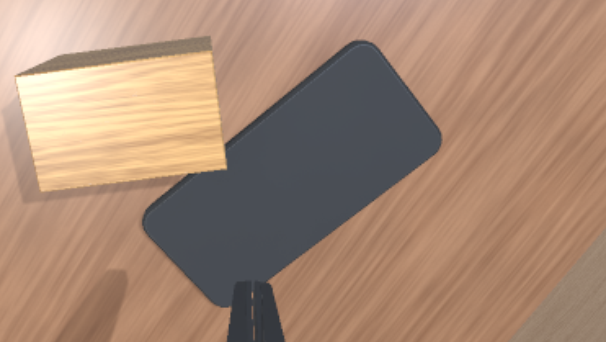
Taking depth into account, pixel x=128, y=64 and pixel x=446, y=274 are 20.9 cm apart.
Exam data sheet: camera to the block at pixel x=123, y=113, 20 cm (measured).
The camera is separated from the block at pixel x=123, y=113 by 20 cm.
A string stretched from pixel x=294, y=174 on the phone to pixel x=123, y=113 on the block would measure 10.5 cm.
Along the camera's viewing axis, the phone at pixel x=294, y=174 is 28.2 cm out.
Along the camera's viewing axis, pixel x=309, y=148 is 27.9 cm out.
